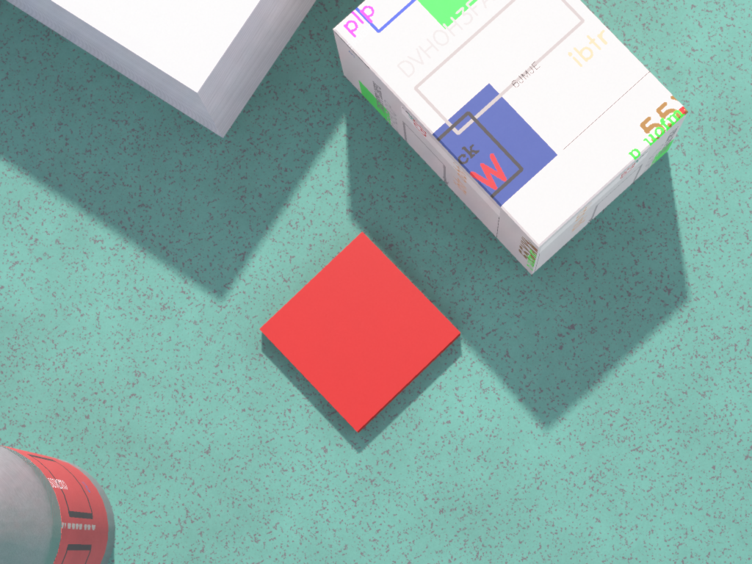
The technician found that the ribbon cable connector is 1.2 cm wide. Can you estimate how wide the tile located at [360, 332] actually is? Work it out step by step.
Distance ≈ 72.3 cm
Edge pixels: (309, 380), (411, 282)
Span in the image = √((411 − 309)² + (380 − 282)²) = 141 px
Focal length ≈ 1750 px
Actual span = distance × span in the image / focal length = 72.3 × 141 / 1750 = 5.8 cm
